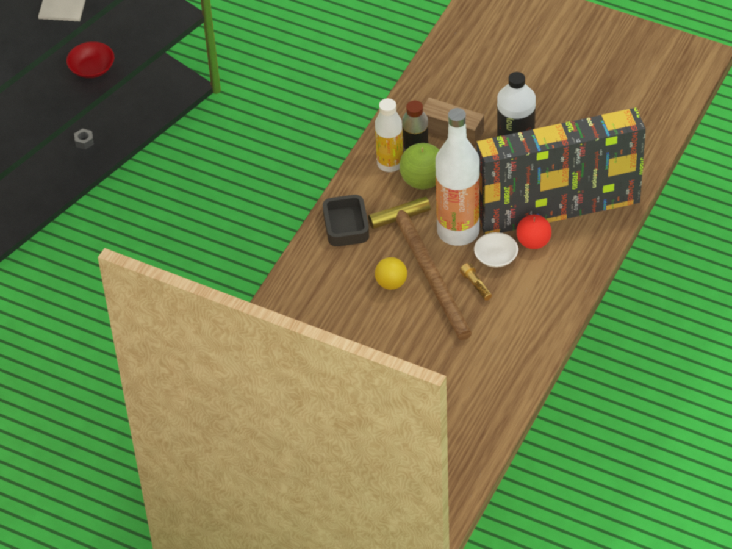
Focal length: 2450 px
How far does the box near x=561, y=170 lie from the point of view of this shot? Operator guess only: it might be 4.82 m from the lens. 4.29 m
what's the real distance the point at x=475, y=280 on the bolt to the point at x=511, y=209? 0.15 m
